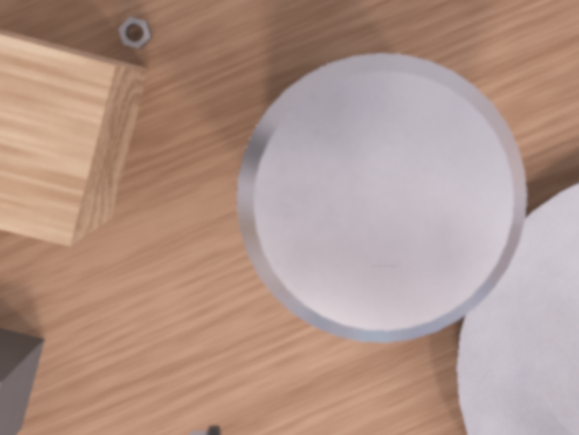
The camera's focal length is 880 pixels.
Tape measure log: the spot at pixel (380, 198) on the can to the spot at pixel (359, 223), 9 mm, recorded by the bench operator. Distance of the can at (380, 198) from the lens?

It's 237 mm away.

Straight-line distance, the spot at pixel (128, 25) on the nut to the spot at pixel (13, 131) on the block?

I get 78 mm.

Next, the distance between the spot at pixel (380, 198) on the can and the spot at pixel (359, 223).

No need to estimate: it's 9 mm.

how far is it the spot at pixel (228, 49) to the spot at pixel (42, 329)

It comes to 145 mm.

